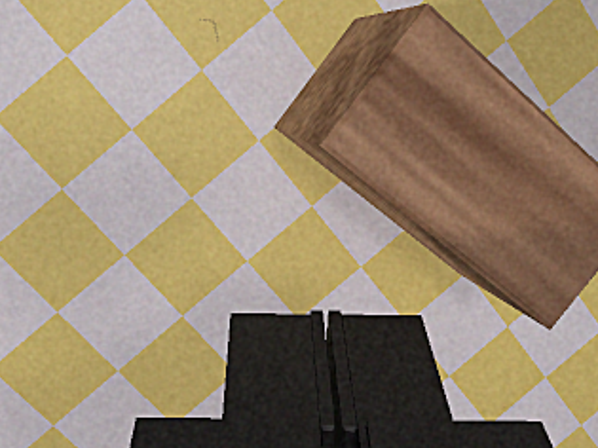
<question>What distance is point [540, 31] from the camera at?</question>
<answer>18.7 centimeters</answer>
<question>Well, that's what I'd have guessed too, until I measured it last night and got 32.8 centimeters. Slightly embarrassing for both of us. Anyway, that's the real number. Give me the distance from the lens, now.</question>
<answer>32.8 centimeters</answer>
